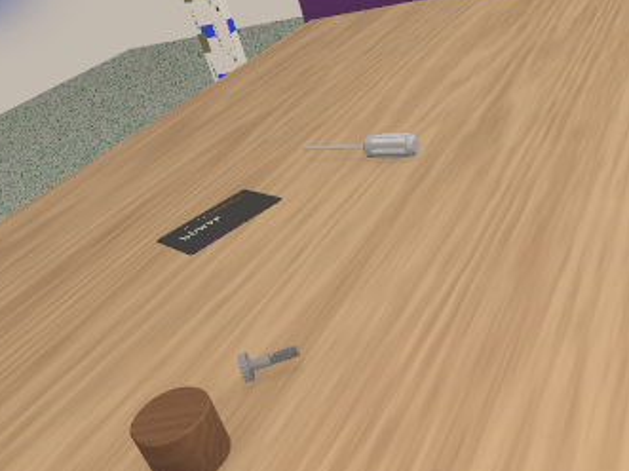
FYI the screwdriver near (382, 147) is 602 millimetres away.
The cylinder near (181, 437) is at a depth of 312 millimetres.
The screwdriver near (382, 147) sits 602 millimetres from the camera.
